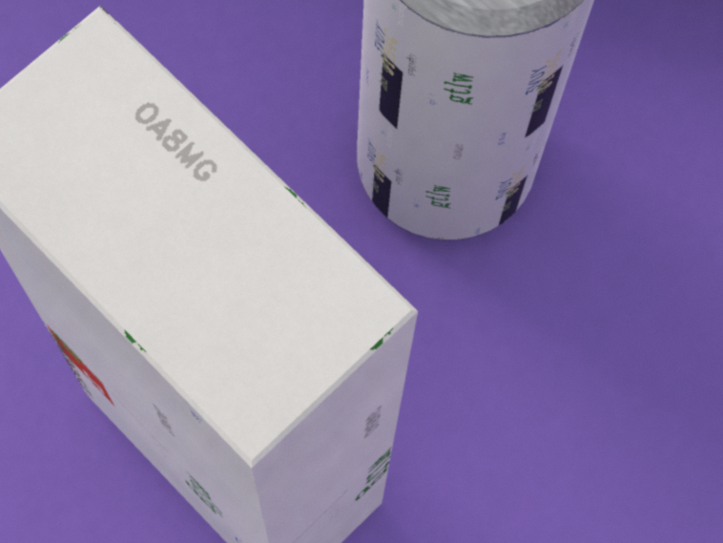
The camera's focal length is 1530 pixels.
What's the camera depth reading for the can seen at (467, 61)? 33.8 cm
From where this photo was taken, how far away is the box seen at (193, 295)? 25.6 cm
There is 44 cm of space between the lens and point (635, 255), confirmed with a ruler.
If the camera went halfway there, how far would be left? 22 cm
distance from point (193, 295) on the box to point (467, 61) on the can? 10.7 cm
